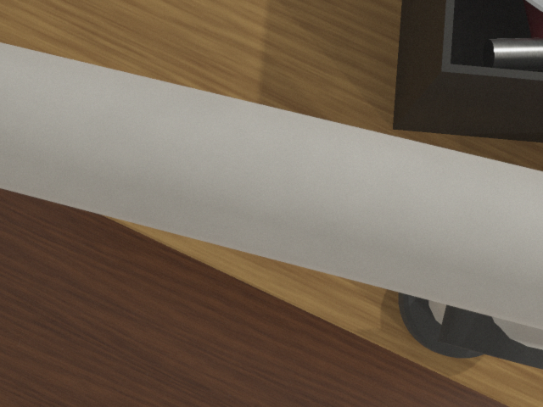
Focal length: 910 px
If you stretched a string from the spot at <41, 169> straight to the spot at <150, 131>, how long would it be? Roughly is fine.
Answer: The segment joining the spot at <41, 169> and the spot at <150, 131> has a length of 5 centimetres.
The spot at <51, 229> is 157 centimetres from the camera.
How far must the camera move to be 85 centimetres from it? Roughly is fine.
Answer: That comes to 72 centimetres.
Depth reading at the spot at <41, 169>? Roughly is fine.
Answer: The camera is separated from the spot at <41, 169> by 37 centimetres.
